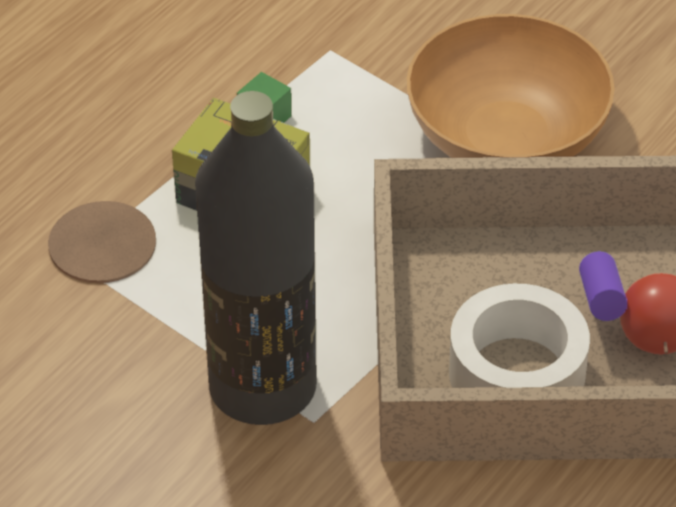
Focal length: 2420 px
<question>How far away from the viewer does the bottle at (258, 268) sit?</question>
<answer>around 179 cm</answer>
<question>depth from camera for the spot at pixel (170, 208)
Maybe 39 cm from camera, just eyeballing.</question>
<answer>around 209 cm</answer>
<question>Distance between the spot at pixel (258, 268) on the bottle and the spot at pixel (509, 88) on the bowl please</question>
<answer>around 47 cm</answer>
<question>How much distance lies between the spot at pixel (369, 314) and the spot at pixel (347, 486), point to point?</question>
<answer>around 18 cm</answer>
